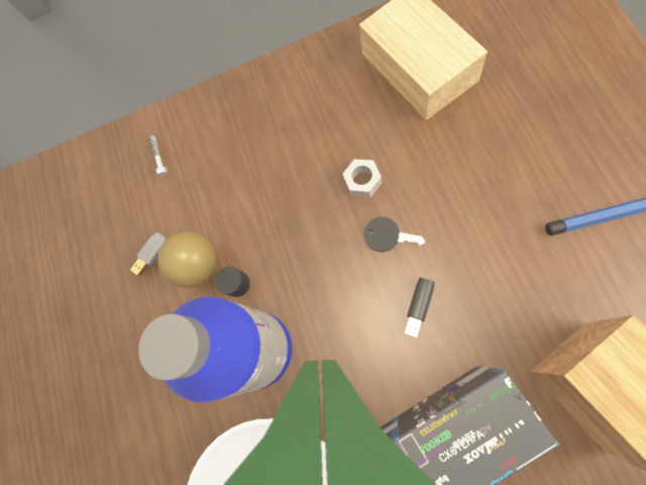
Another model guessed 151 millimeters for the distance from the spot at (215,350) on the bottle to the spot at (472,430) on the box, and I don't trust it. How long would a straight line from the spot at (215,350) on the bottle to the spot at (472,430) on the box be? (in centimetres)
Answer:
13.4 centimetres
